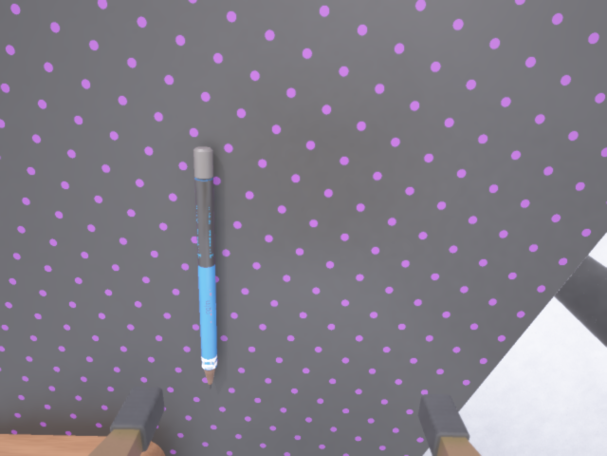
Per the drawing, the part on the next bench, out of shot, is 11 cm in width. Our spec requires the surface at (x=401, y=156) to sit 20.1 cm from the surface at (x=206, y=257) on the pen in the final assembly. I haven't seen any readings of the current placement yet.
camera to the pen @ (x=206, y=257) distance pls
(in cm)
18.3 cm
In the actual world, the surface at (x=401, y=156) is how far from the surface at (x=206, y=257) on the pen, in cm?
10.2 cm
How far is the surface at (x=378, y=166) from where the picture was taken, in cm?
17 cm
